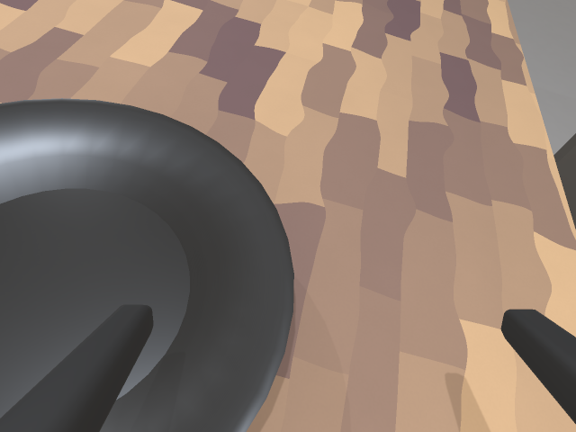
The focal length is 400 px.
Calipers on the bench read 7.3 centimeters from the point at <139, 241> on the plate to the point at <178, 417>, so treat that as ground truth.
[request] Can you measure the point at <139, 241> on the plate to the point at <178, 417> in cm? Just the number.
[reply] 7.3
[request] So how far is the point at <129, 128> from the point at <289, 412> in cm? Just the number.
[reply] 13.8
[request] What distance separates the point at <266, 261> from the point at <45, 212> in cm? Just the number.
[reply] 9.5
